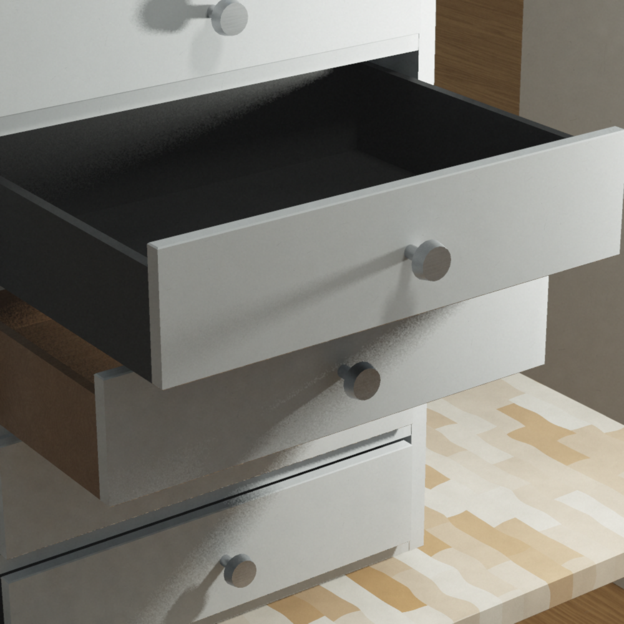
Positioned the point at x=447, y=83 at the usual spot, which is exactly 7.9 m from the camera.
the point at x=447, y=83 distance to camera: 7.9 m.
